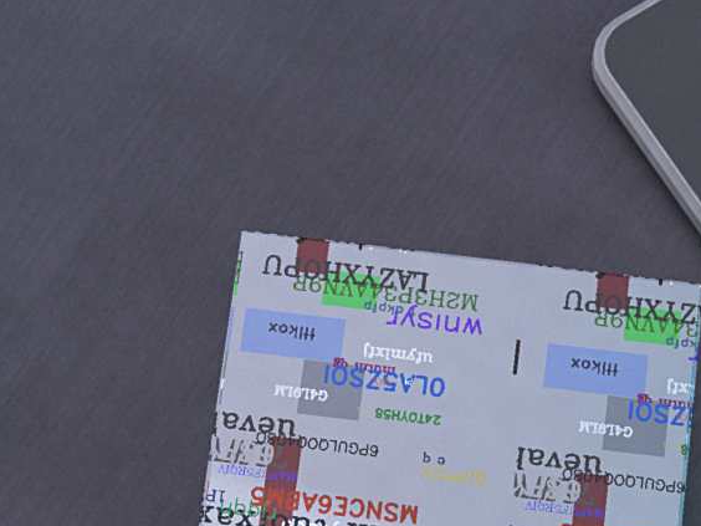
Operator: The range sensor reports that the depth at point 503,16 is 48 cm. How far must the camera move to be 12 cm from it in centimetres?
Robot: 36 cm
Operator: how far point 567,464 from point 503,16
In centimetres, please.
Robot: 8 cm
